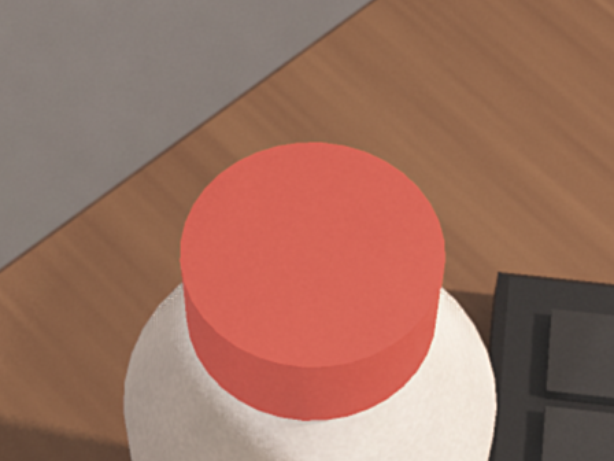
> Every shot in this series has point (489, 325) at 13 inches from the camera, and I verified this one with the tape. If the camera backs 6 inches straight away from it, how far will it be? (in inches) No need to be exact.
19 inches
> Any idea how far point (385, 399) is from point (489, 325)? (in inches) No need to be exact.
5 inches
